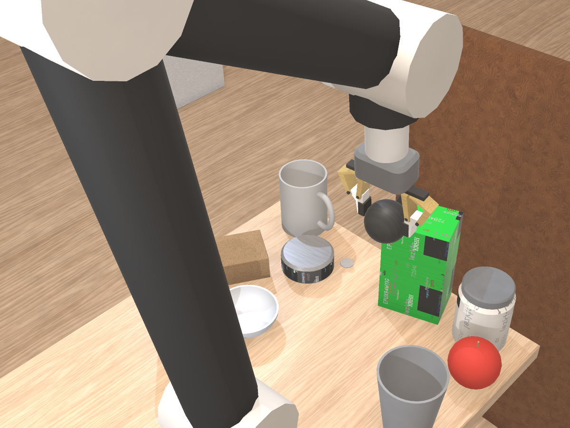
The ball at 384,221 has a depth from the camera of 0.88 meters.
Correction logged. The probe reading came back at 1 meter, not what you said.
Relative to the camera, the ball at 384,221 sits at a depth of 1 meter.
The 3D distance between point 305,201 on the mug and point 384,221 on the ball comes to 0.33 meters.
